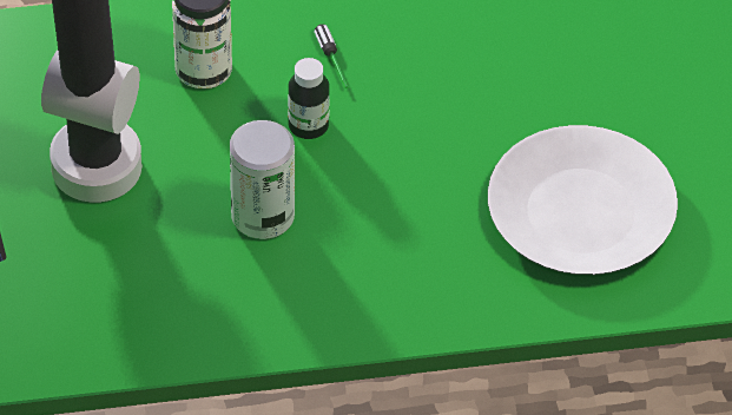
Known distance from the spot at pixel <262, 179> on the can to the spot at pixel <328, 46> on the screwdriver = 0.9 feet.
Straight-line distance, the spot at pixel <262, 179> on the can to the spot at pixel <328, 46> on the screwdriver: 0.9 feet.
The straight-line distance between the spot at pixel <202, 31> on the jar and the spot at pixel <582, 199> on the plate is 1.4 feet.
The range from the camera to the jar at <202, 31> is 11.1 feet.
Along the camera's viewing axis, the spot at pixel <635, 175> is 11.1 feet out.
